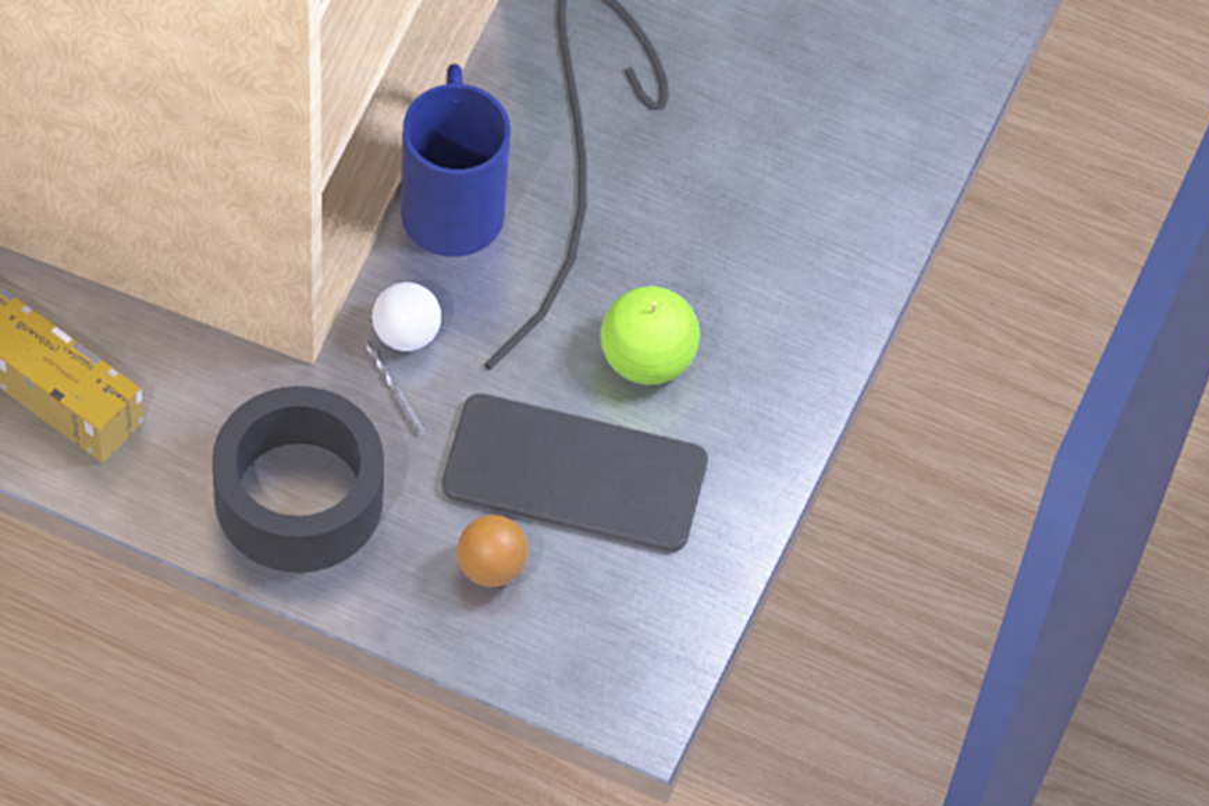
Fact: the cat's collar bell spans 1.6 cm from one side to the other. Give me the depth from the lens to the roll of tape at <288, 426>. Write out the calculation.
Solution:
Physical size ~ 10.2 cm
Edges: (213, 479), (383, 479)
Size in pixels = 383 - 213 = 170 px
Focal length ~ 4090 px
Distance from the camera = focal length * physical size / size in pixels = 4090 * 10.2 / 170 = 245.4 cm
